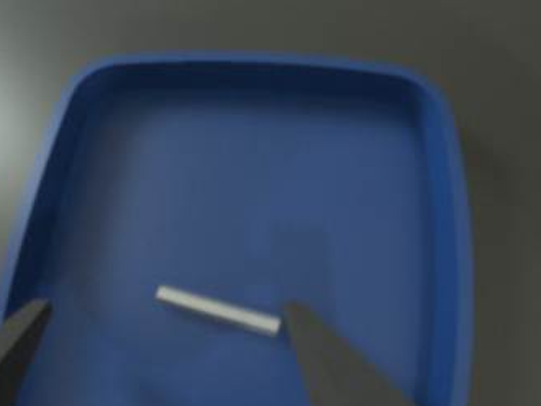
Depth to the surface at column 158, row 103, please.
approx. 194 millimeters
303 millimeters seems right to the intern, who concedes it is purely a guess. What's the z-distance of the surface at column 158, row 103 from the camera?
approx. 194 millimeters
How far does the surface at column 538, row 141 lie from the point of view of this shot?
approx. 194 millimeters
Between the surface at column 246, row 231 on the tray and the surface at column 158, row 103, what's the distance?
approx. 89 millimeters
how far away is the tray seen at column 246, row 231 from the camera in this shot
approx. 165 millimeters
